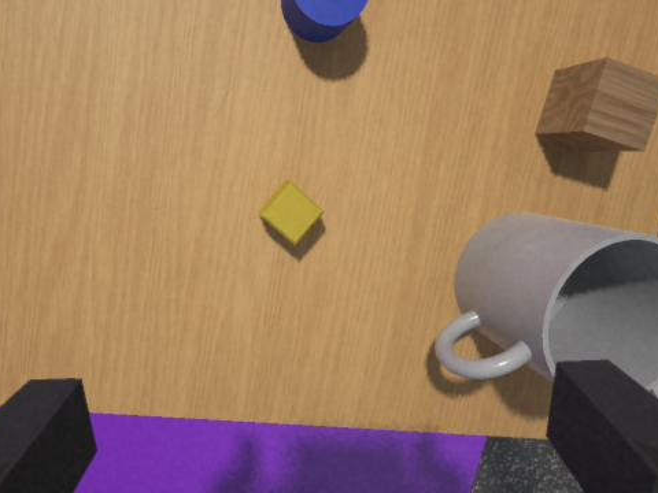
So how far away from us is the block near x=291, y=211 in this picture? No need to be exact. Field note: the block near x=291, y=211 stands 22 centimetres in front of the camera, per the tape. 22 centimetres
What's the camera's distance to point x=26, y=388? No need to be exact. 8 centimetres
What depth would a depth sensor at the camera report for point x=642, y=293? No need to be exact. 24 centimetres
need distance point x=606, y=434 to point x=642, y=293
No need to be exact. 20 centimetres
